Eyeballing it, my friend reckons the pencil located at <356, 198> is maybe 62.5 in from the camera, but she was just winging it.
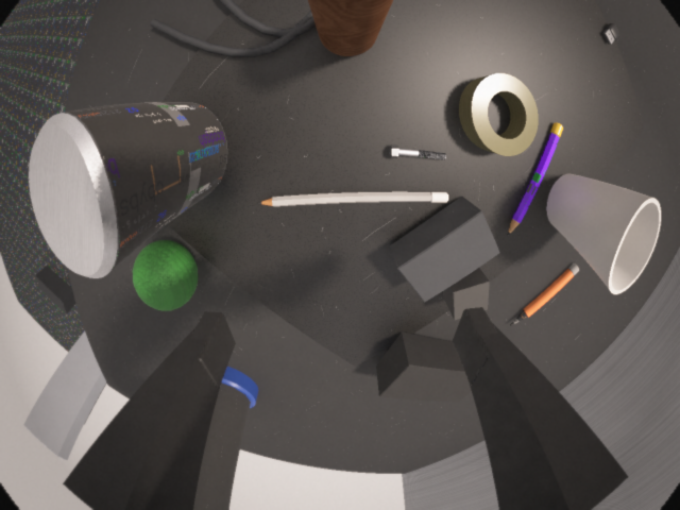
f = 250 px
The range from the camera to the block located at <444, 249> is 6 in.
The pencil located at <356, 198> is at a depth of 6.4 in.
